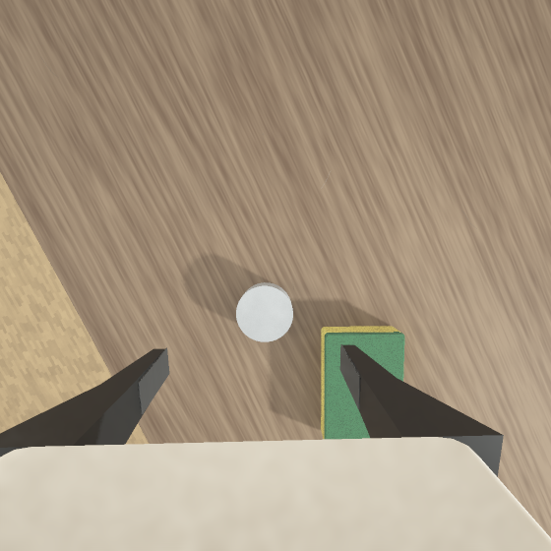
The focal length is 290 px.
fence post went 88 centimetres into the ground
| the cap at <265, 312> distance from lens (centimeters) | 27 |
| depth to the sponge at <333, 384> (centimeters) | 27 |
